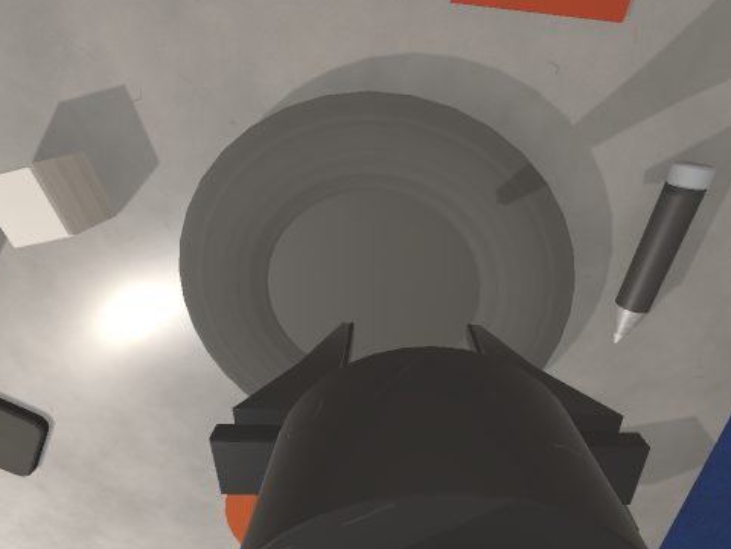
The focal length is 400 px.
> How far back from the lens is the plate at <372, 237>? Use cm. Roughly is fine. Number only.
21
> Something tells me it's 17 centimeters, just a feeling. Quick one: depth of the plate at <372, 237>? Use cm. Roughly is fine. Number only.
21
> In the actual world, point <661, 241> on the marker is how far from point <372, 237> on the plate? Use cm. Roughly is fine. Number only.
14
